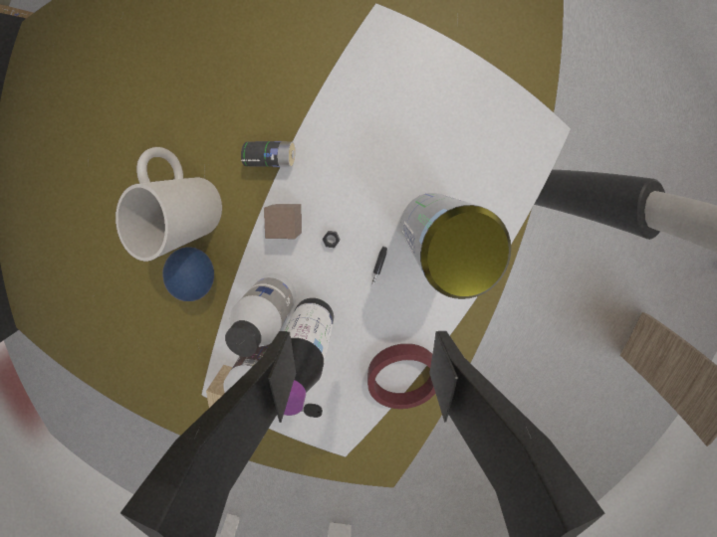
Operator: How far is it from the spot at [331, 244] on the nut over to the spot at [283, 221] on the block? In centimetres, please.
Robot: around 5.8 cm
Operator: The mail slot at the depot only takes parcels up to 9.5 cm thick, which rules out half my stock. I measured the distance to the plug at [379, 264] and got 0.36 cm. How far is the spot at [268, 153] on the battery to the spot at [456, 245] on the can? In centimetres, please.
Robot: around 19.1 cm
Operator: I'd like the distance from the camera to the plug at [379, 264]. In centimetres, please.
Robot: That 0.36 cm doesn't fit this picture. I'd estimate 30.1 cm.
